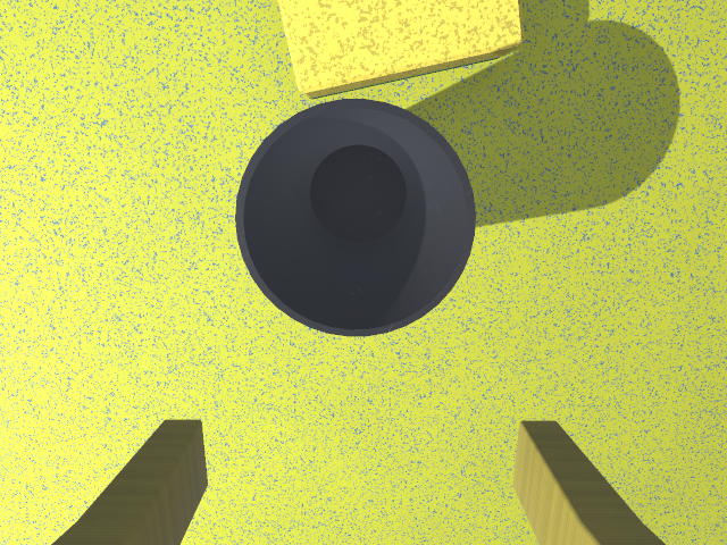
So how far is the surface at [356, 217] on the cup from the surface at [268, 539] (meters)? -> 0.251 metres
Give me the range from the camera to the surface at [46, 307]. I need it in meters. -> 0.281 metres
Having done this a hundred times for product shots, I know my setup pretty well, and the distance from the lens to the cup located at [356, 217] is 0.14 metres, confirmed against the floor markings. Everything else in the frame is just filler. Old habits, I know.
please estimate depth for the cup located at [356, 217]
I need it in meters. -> 0.14 metres
